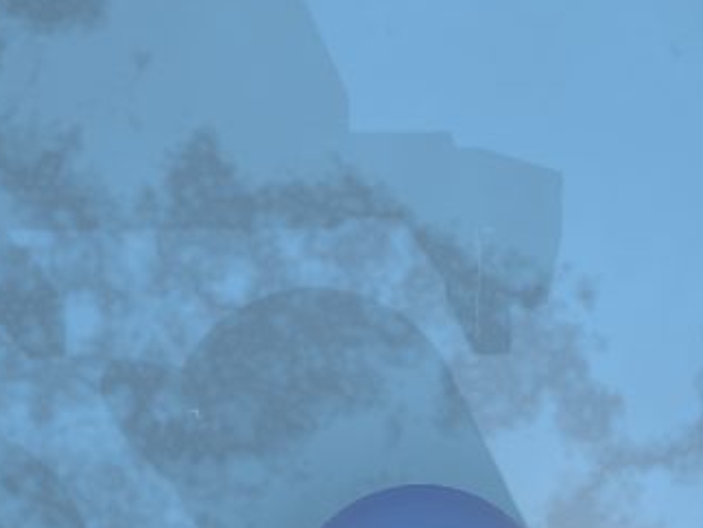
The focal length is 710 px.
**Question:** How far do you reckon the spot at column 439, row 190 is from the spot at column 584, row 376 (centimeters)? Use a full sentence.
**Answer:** The vector from the spot at column 439, row 190 to the spot at column 584, row 376 has a length of 7cm.

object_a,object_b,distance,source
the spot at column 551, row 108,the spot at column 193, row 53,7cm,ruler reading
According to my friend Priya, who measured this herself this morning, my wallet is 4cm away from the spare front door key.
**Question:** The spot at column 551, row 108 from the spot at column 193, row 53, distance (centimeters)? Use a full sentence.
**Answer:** In the real scene, the spot at column 551, row 108 and the spot at column 193, row 53 are separated by 7cm, point to point.

